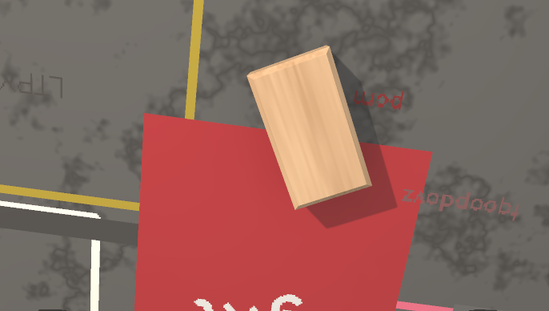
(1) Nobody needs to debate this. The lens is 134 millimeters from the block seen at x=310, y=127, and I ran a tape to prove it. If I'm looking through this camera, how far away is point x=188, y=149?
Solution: 153 millimeters
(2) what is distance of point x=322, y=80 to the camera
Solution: 130 millimeters
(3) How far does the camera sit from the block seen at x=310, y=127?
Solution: 134 millimeters
